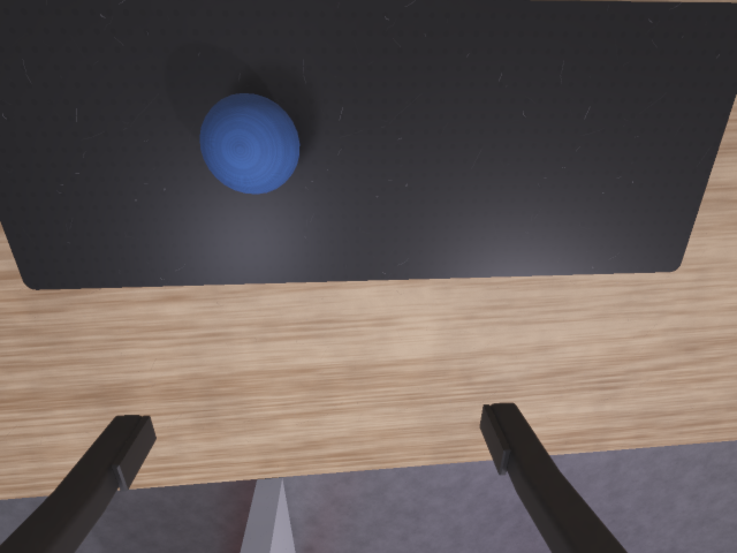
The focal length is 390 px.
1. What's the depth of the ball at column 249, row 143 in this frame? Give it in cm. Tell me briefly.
About 24 centimeters from the camera.
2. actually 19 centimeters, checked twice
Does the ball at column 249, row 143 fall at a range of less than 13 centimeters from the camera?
No.
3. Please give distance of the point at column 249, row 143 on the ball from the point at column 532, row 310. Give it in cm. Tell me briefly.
23 centimeters
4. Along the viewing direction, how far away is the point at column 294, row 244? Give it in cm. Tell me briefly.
26 centimeters from the camera.
